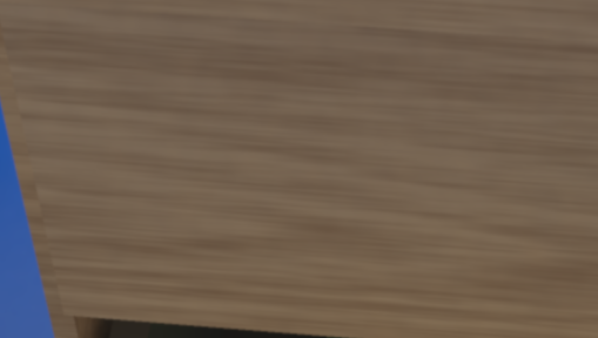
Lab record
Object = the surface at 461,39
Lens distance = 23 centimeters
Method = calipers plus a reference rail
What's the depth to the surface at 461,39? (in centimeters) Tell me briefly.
23 centimeters, going by the figure you gave.
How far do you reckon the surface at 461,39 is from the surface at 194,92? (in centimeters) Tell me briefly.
3.8 centimeters
